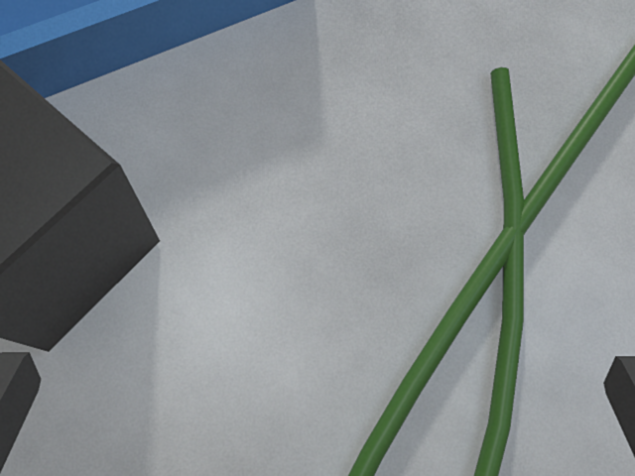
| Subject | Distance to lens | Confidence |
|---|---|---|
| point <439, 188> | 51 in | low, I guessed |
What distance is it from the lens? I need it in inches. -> 8.2 in
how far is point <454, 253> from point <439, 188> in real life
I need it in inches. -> 0.9 in
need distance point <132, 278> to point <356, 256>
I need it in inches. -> 2.9 in
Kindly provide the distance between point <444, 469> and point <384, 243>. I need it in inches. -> 2.9 in
